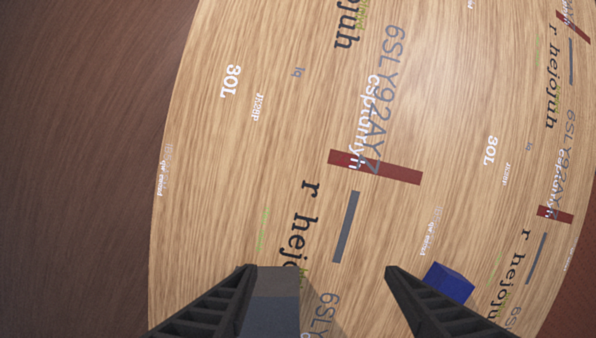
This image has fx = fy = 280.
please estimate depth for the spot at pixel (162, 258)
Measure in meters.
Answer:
0.186 m.
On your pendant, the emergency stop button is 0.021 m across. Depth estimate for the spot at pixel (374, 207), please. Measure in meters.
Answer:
0.18 m.
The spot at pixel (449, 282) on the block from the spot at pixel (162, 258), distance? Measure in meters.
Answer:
0.205 m.
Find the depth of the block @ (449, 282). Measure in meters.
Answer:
0.161 m.
